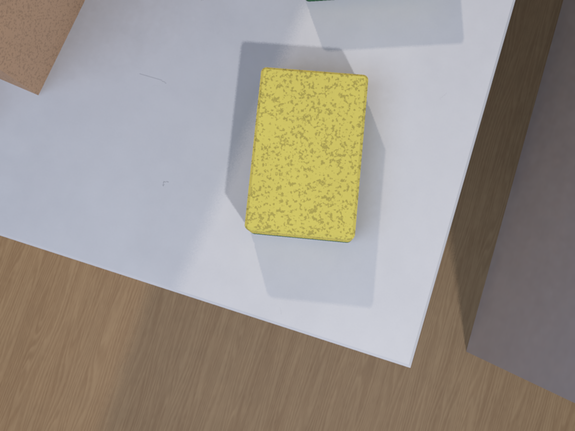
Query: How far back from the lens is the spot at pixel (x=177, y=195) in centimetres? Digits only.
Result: 40
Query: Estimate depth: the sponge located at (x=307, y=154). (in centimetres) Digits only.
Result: 36
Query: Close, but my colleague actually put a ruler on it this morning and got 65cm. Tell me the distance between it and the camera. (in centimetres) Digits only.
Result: 65
